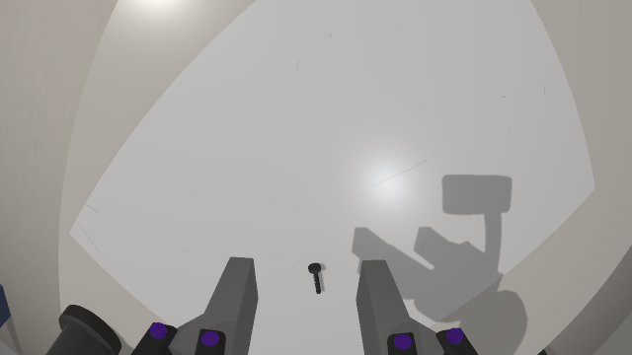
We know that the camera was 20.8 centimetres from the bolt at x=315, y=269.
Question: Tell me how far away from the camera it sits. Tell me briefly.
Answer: 20.8 centimetres.

